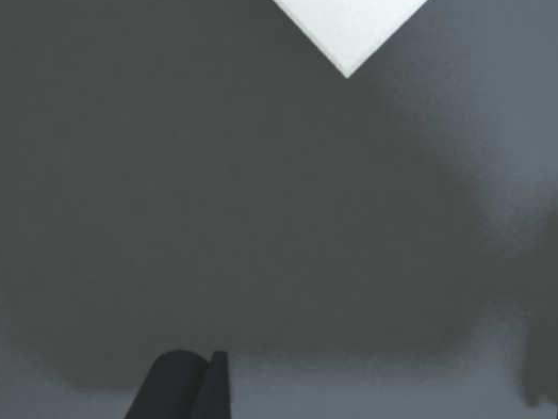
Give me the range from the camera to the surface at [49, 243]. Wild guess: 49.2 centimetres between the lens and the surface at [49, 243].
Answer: 11.8 centimetres
